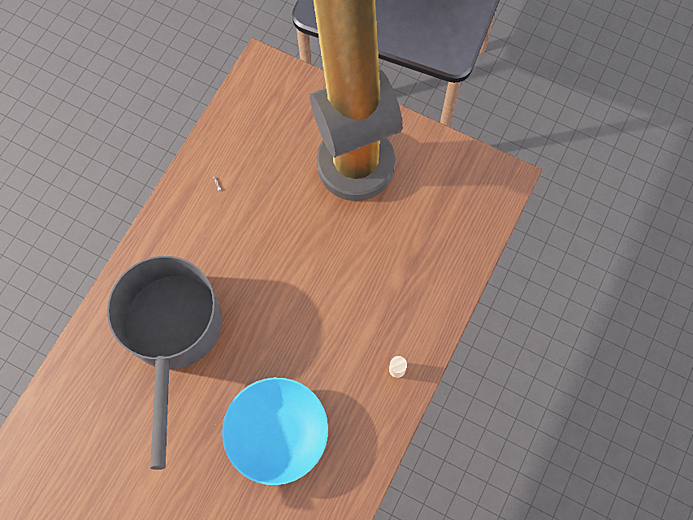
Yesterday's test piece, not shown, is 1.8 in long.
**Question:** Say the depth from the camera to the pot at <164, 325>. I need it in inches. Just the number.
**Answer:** 54

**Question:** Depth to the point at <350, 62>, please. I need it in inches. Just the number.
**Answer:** 43.8

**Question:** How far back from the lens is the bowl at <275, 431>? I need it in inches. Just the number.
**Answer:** 51.7

